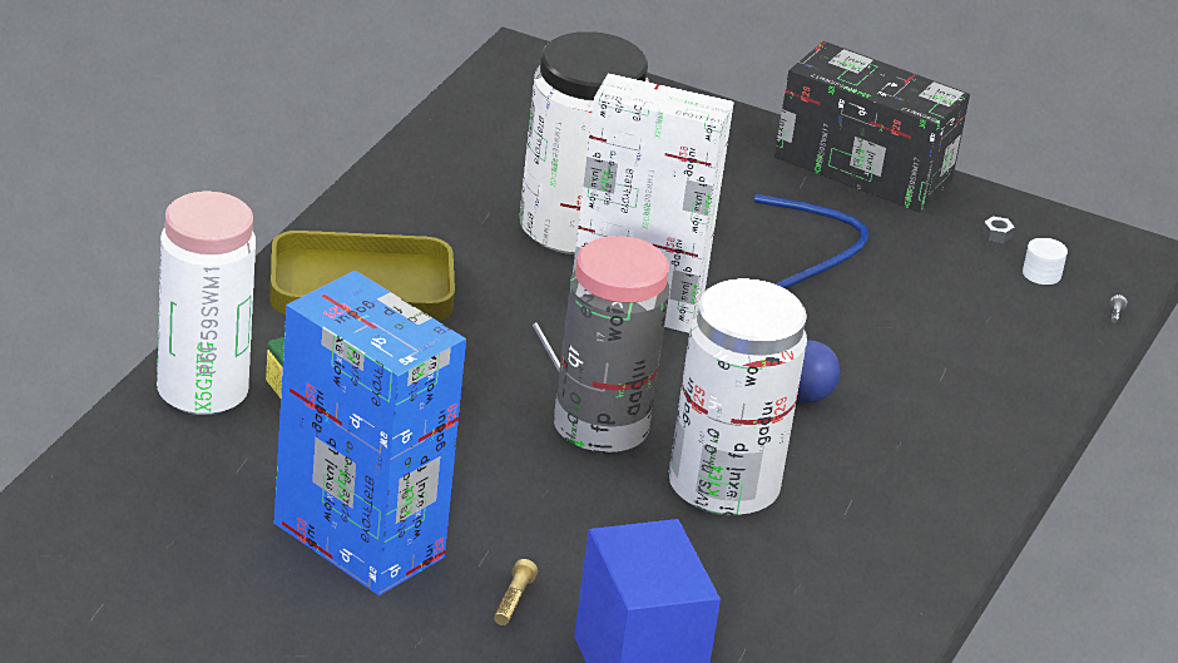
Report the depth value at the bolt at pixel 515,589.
Looks like 2 metres.
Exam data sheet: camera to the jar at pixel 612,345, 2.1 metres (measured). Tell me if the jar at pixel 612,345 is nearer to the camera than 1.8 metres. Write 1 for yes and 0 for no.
0
